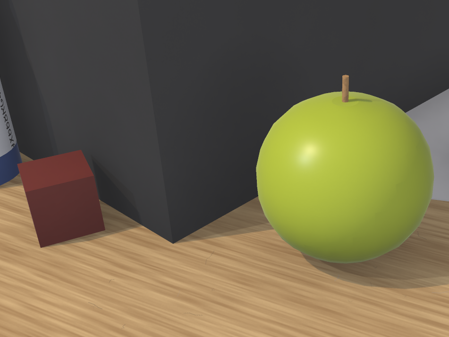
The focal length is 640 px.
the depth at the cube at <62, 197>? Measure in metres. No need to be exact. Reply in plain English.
That's 0.28 m.
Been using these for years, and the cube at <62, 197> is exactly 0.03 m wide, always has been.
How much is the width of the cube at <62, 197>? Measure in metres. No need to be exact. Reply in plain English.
I'll go with the given 0.03 m.
